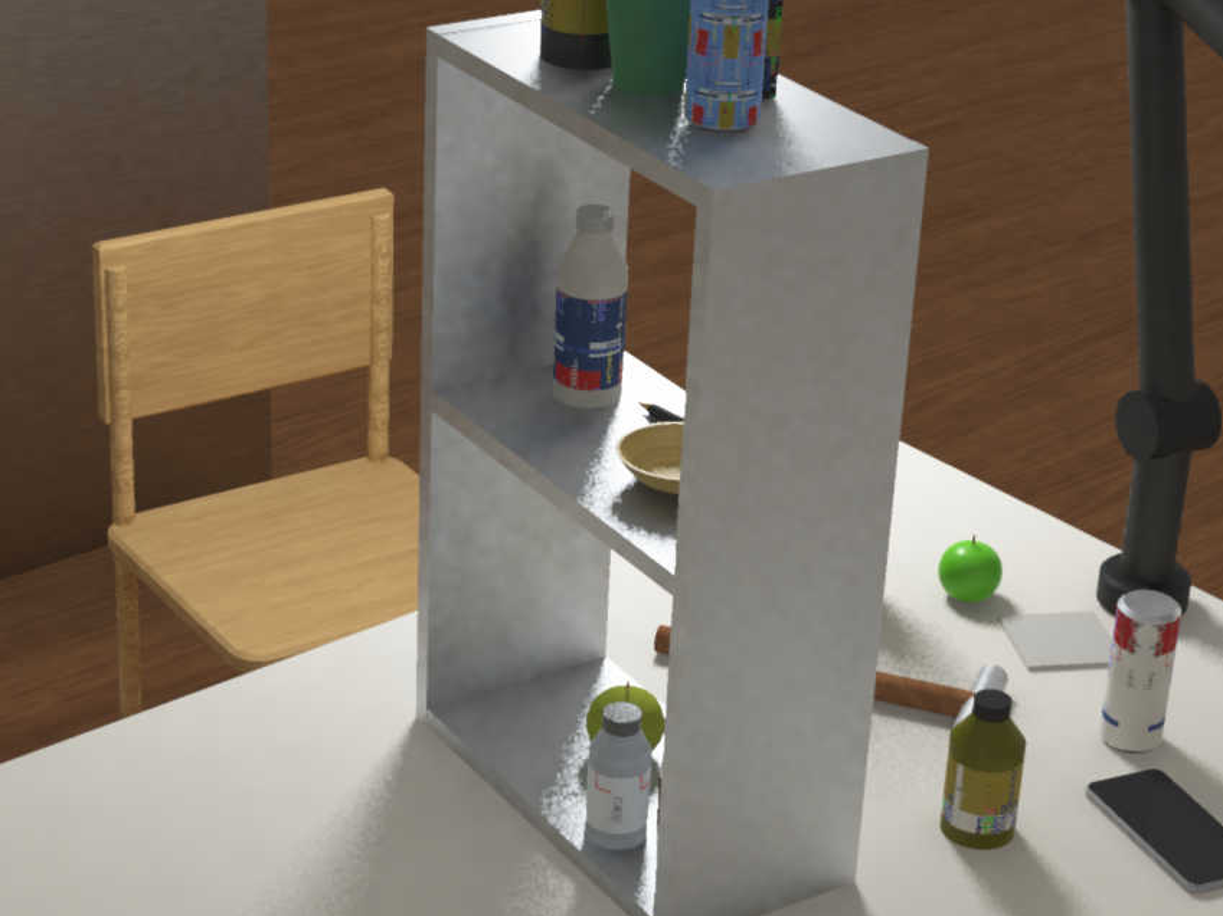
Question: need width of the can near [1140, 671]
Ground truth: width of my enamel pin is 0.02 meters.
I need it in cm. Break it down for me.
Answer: Distance from the camera: about 234.9 cm
Edges: (1108, 667), (1169, 676)
Span in pixels = sqrt((1169 - 1108)^2 + (676 - 667)^2) = 62 px
Focal length: about 2800 px
Real span = distance from the camera * span in pixels / focal length = 234.9 * 62 / 2800 = 5.2 cm
